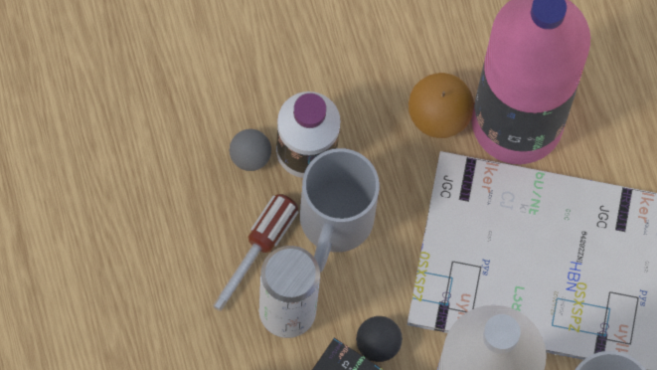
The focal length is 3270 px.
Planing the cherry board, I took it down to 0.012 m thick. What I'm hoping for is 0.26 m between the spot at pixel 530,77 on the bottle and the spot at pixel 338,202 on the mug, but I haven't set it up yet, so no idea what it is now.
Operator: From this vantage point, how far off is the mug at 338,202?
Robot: Approximately 3.08 m
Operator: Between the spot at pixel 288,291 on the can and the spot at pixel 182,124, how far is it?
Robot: Approximately 0.26 m
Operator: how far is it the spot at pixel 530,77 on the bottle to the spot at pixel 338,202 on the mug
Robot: Approximately 0.29 m
